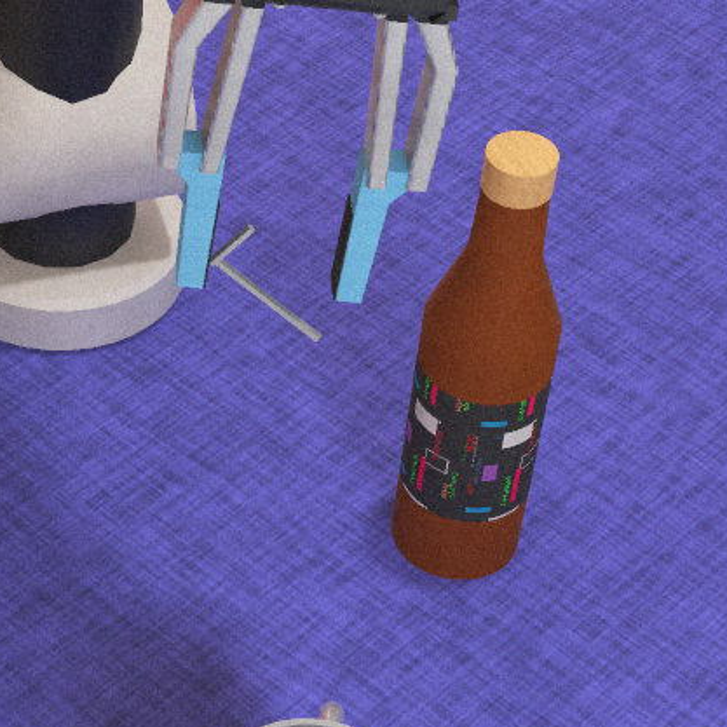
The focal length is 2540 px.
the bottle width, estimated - 0.058 m
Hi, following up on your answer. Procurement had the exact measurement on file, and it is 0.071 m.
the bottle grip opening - 0.071 m
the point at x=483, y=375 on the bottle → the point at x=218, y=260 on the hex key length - 0.242 m
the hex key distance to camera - 1.149 m
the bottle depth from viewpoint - 1.329 m
